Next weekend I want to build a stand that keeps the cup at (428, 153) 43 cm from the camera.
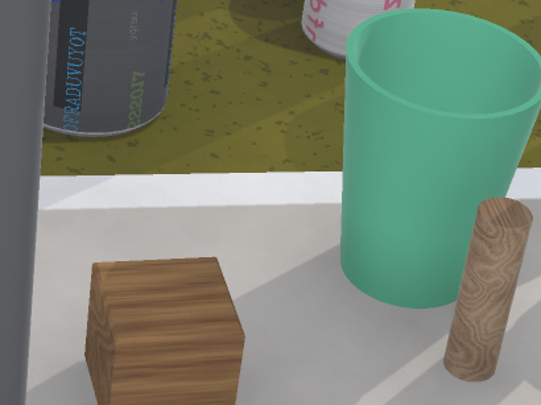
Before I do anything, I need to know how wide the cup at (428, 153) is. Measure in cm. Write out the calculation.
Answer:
Depth: about 79.1 cm
Edges: (343, 156), (519, 161)
Apparent size = sqrt((519 - 343)^2 + (161 - 156)^2) = 176 px
Focal length: about 2010 px
True size = depth * apparent size / focal length = 79.1 * 176 / 2010 = 6.9 cm
